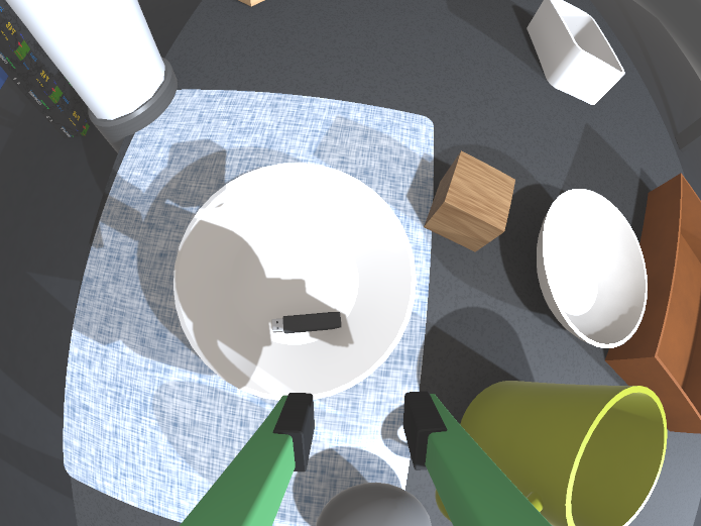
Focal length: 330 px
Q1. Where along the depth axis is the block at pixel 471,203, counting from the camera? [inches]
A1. About 7.6 inches.

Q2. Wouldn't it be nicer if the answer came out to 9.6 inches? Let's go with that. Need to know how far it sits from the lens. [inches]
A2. 7.6 inches from the camera.

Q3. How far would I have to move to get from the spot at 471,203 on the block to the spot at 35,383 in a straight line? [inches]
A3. About 53.5 inches, straight-line.

